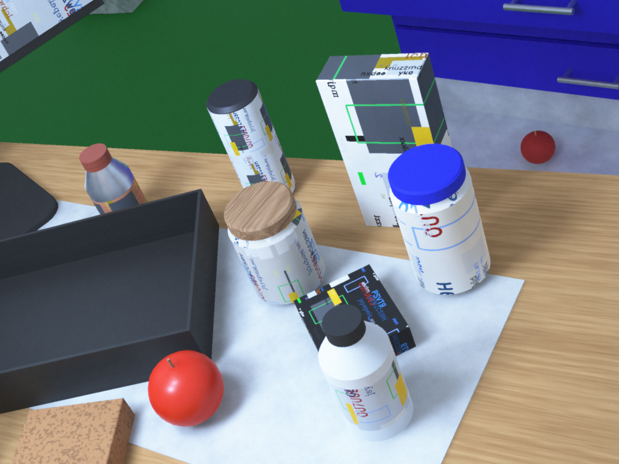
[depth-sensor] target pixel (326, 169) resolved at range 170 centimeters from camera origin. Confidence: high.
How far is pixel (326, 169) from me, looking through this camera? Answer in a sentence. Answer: It's 170 centimeters away.
